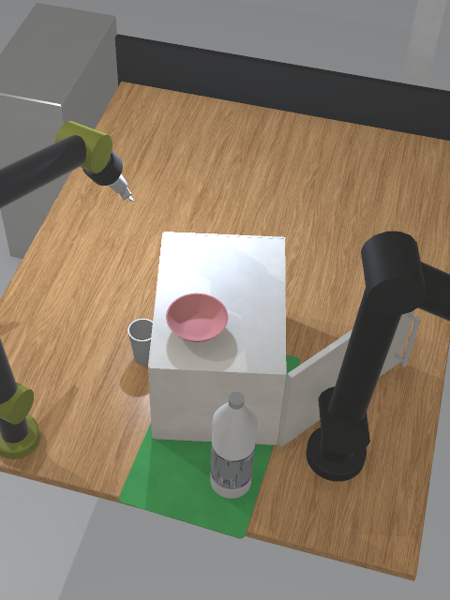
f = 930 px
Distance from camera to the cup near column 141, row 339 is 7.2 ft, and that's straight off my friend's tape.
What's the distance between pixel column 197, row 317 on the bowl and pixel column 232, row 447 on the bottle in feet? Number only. 1
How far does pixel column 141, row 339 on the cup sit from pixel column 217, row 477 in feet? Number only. 1.4
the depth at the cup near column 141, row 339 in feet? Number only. 7.2
